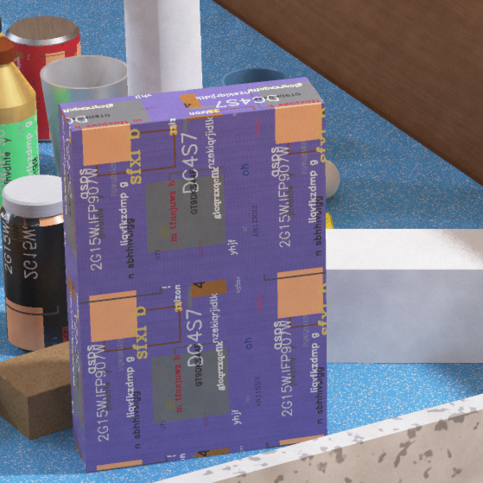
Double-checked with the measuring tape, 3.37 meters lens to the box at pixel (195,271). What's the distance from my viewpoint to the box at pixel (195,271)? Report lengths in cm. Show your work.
Depth ≈ 337.0 cm (as stated)
Answer: 337.0 cm
